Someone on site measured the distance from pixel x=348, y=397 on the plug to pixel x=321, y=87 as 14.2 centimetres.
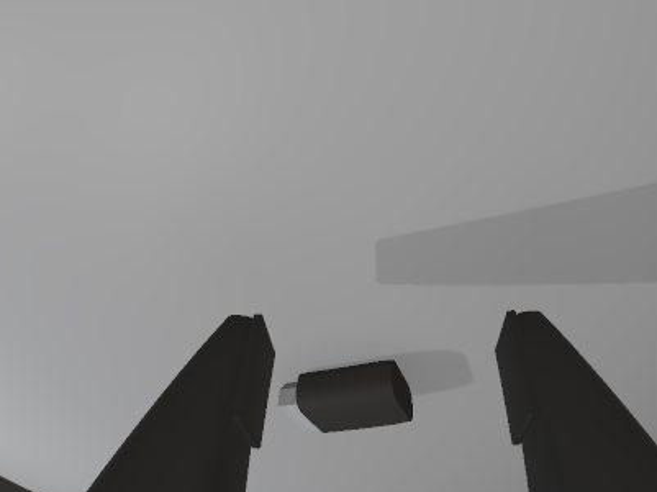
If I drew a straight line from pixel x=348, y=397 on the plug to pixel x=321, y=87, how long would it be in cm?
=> 14.2 centimetres
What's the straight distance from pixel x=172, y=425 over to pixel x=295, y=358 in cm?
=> Roughly 11.3 centimetres
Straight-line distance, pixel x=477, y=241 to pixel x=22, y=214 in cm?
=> Roughly 19.7 centimetres
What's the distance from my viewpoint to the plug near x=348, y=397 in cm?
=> Roughly 20.2 centimetres
